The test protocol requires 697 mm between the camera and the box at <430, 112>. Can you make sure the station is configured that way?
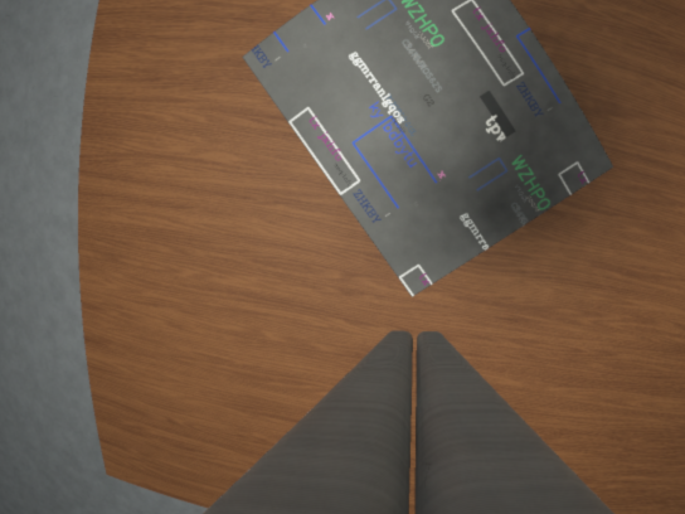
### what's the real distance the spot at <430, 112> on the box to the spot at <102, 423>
roughly 614 mm

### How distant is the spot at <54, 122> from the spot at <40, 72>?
roughly 178 mm

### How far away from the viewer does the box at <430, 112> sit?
roughly 368 mm

